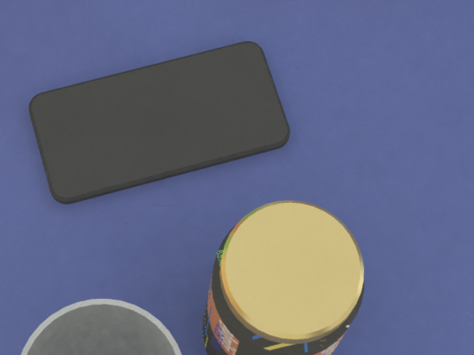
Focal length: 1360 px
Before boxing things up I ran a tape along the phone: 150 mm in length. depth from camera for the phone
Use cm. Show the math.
Physical size = 15.0 cm (your figure)
Endpoints: (39, 152), (275, 90)
Apparent size = sqrt((275 - 39)^2 + (152 - 90)^2) = 244 px
Depth = focal length * physical size / apparent size = 1360 * 15.0 / 244 = 83.6 cm
